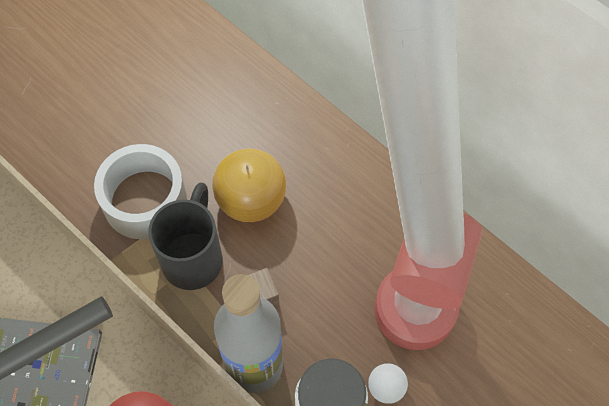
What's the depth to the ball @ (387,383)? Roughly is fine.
Approx. 84 centimetres.
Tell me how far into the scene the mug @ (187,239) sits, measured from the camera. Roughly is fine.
Approx. 94 centimetres.
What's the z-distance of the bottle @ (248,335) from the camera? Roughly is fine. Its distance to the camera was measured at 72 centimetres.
72 centimetres.
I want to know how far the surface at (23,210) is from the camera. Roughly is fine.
Approx. 95 centimetres.
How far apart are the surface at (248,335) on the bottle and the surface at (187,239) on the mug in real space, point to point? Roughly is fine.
Approx. 24 centimetres.
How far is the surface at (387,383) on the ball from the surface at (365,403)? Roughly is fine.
Approx. 9 centimetres.
